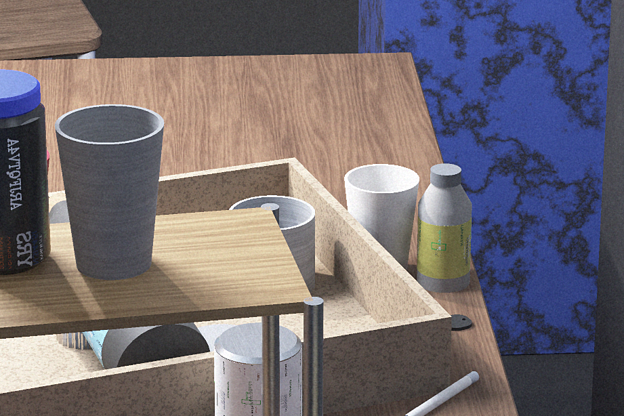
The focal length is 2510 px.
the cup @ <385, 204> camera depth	2.4 m
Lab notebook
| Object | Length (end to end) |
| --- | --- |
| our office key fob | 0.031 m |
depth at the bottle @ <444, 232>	2.4 m
